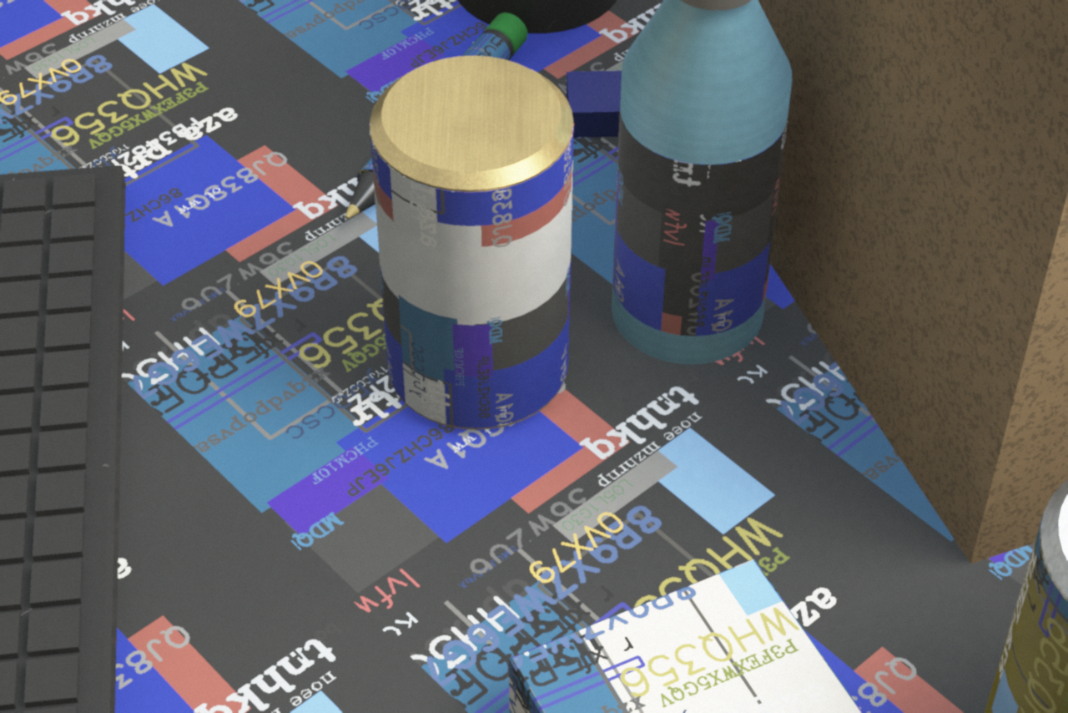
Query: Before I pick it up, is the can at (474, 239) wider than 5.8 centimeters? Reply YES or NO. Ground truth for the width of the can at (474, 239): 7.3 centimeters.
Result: YES
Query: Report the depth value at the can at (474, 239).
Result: about 73.9 centimeters
